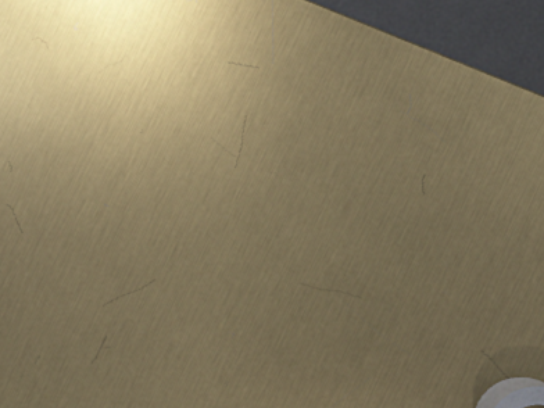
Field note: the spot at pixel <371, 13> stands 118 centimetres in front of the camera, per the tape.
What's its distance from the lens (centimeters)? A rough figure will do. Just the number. 118
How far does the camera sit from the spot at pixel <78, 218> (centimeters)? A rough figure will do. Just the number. 28
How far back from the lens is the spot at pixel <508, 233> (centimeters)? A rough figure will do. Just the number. 25
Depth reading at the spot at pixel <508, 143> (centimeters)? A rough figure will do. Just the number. 26
